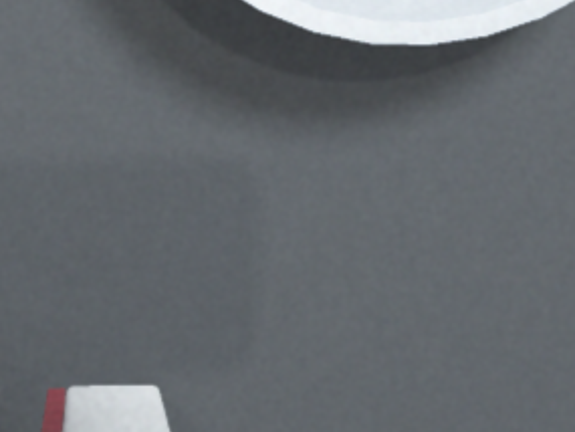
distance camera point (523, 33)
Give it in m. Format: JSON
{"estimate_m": 0.194}
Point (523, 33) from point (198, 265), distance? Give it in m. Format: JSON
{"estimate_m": 0.067}
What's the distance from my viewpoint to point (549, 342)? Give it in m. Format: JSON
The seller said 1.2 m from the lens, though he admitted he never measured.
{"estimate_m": 0.213}
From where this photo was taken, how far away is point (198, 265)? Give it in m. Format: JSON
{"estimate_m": 0.198}
